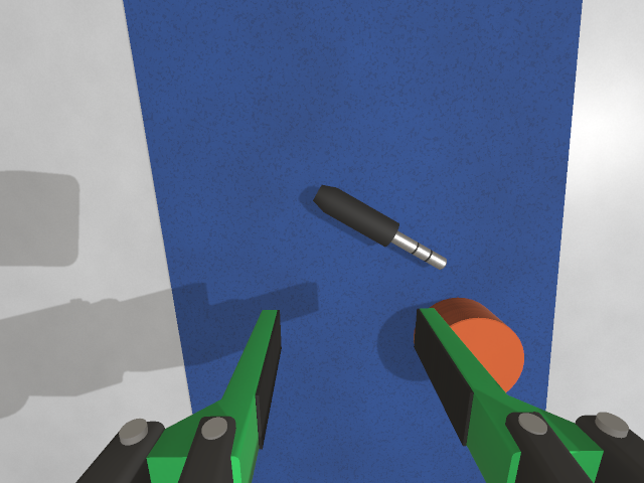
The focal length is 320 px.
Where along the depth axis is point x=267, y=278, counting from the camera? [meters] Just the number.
0.17
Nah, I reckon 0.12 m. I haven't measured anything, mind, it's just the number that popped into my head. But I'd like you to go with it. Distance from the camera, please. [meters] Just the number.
0.17
